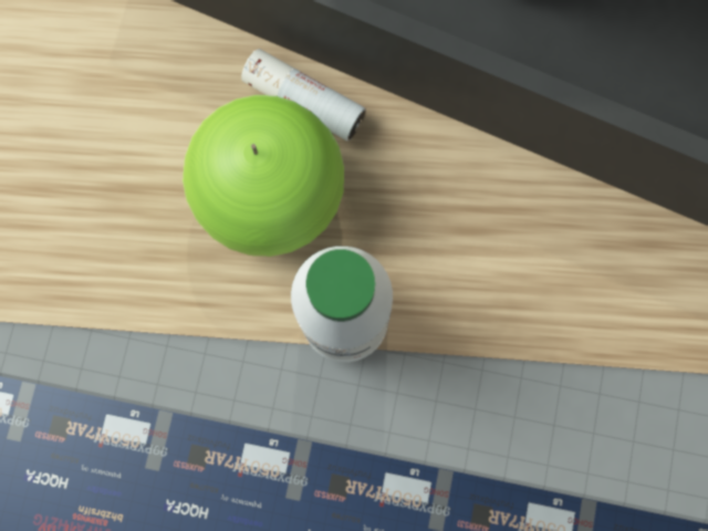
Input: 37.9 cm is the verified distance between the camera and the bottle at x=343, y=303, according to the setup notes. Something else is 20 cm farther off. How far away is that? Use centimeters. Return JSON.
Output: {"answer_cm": 57.9}
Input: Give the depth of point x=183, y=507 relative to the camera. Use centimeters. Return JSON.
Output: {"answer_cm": 105.4}
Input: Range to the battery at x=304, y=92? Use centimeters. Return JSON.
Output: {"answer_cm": 49.1}
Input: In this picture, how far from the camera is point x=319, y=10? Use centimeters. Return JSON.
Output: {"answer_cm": 45.2}
